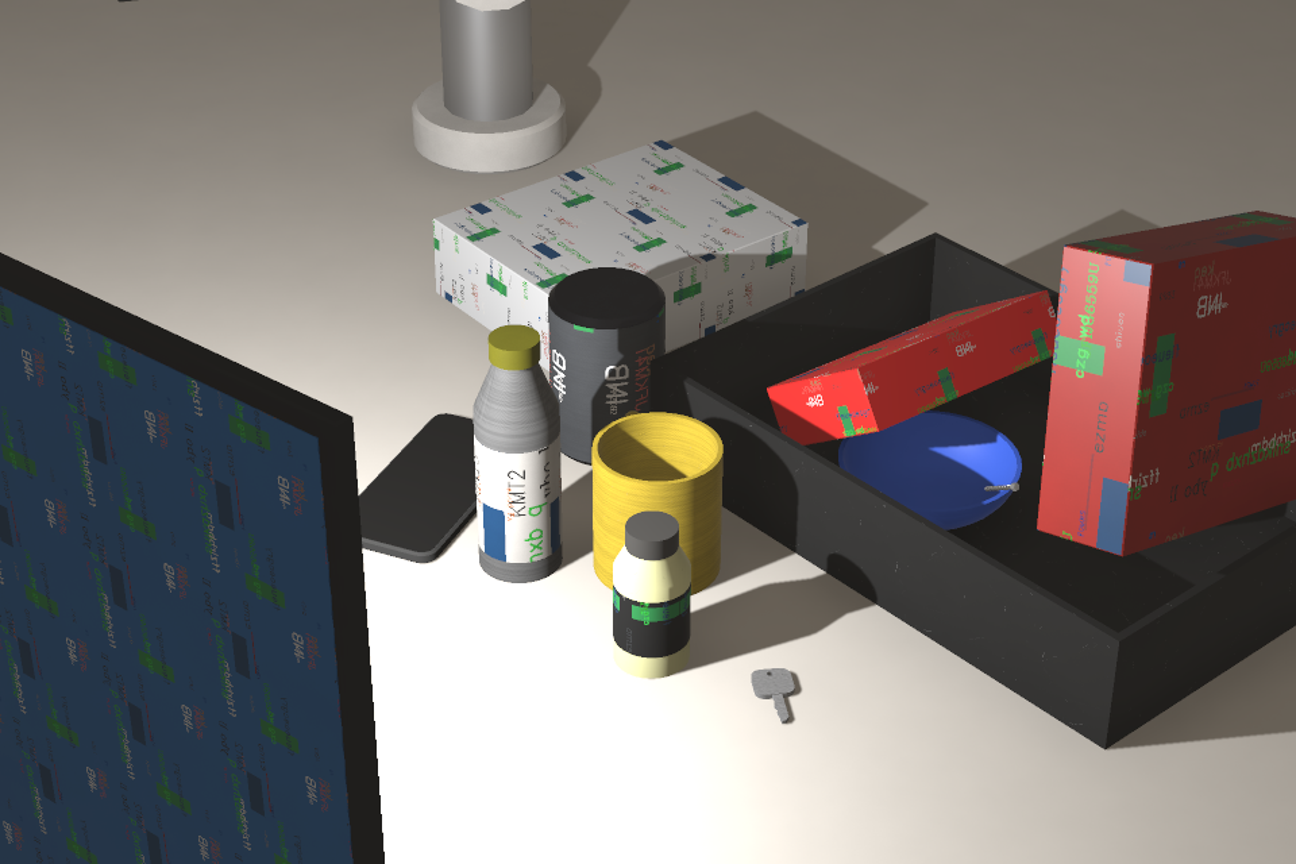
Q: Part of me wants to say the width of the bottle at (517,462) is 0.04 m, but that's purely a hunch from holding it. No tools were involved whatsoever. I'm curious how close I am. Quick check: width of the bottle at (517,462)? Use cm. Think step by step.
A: Distance ≈ 146.3 cm
Edge pixels: (475, 454), (559, 452)
Span in pixels = √((559 - 475)² + (454 - 452)²) = 84 px
Focal length ≈ 2500 px
Actual span = distance × span in pixels / focal length = 146.3 × 84 / 2500 = 4.9 cm
